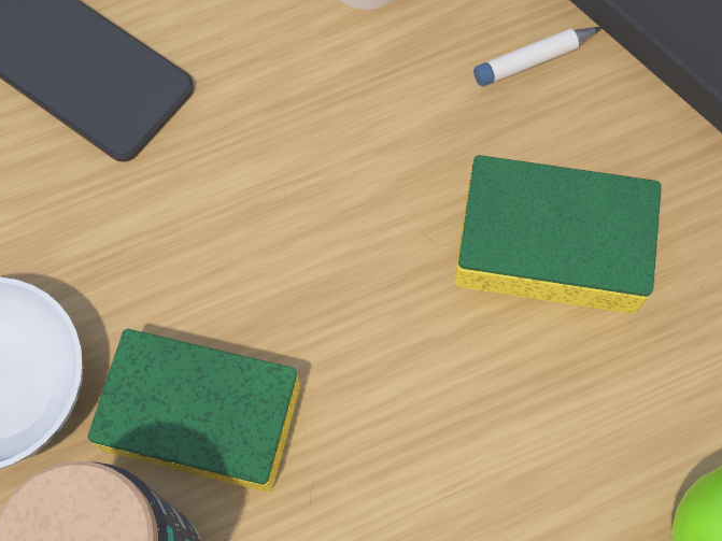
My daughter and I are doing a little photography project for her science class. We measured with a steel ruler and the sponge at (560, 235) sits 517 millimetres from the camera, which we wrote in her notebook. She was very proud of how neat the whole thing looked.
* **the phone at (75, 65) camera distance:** 584 millimetres
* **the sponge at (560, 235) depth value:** 517 millimetres
